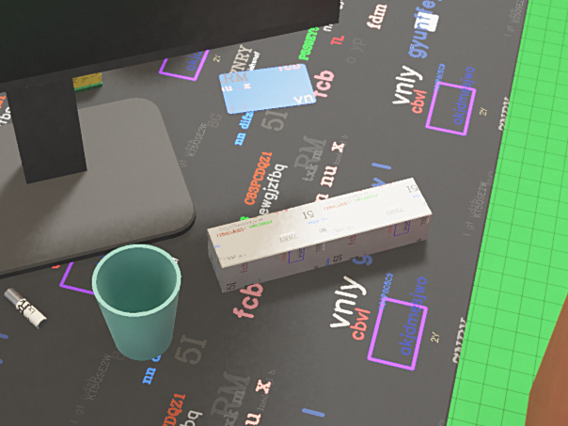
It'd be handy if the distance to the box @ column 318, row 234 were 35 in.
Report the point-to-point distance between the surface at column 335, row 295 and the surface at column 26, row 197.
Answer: 11.3 in
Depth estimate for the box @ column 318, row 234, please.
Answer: 38.1 in
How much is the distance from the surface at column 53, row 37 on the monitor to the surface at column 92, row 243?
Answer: 7.4 in
